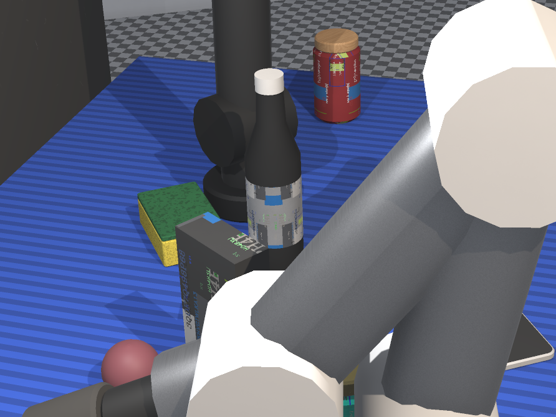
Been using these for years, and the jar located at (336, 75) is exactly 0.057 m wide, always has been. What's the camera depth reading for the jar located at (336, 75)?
1.428 m

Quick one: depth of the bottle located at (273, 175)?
1.099 m

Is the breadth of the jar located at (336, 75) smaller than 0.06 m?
Yes

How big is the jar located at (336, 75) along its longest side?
0.118 m

